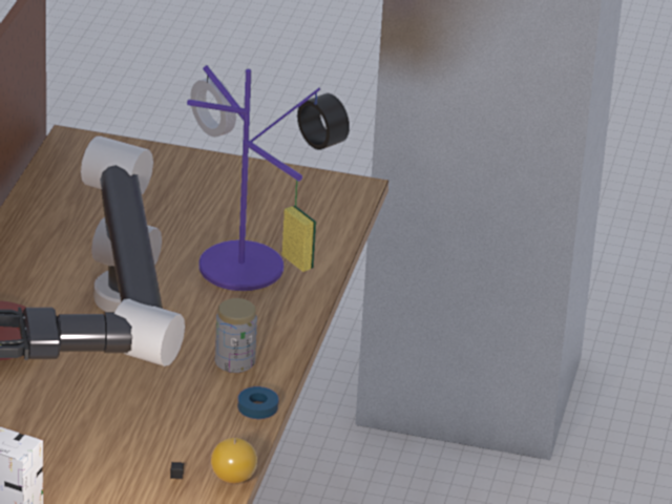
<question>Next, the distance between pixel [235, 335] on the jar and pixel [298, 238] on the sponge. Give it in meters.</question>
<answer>About 0.22 m.</answer>
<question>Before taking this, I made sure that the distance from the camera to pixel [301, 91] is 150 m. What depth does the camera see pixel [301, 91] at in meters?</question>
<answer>About 7.56 m, going by the photo. Is 150 m a typo?</answer>
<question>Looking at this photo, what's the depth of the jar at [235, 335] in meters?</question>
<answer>About 5.06 m.</answer>
